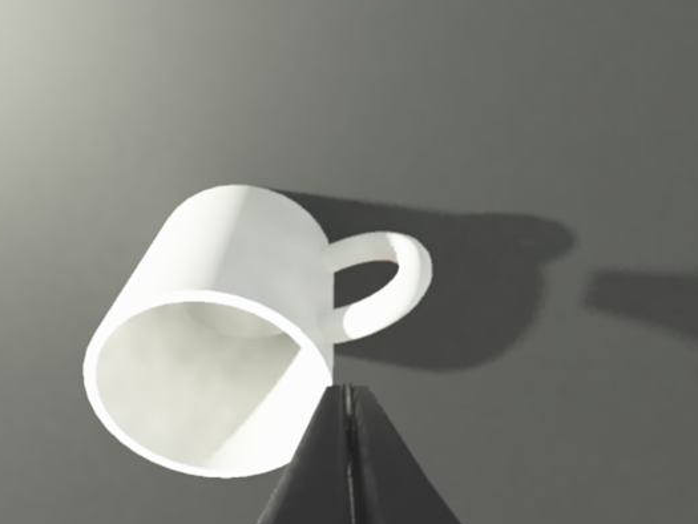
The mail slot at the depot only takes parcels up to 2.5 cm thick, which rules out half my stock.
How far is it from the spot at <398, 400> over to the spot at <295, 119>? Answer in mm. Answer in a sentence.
It's about 143 mm.
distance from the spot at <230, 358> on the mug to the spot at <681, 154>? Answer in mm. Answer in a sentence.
The distance is about 189 mm.
